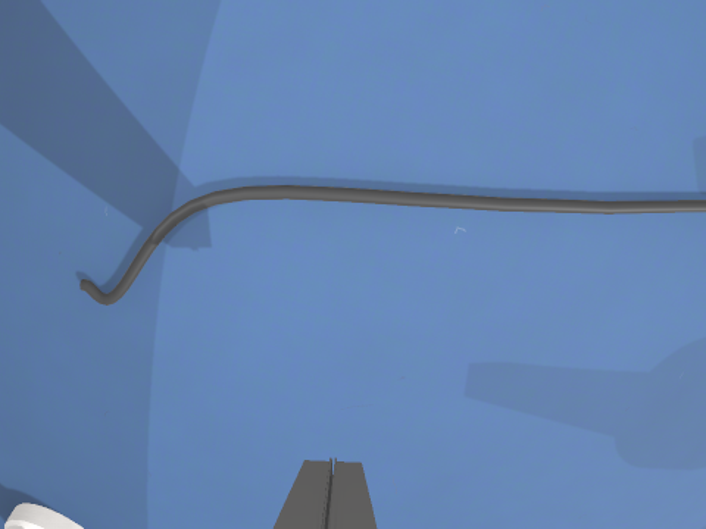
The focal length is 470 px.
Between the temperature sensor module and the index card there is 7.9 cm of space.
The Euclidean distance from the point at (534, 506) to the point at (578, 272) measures 14.6 cm.
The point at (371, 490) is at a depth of 22.5 cm.
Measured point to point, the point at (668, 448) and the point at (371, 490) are 17.3 cm apart.
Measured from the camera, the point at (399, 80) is 15.1 cm away.
